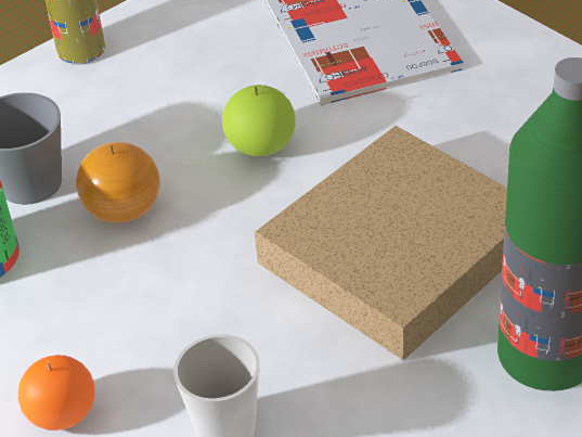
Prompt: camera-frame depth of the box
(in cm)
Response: Approx. 121.4 cm.

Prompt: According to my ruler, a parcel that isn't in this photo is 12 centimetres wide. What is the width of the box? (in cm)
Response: Approx. 18.3 cm.

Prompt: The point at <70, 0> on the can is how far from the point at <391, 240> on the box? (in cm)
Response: Approx. 46.2 cm.

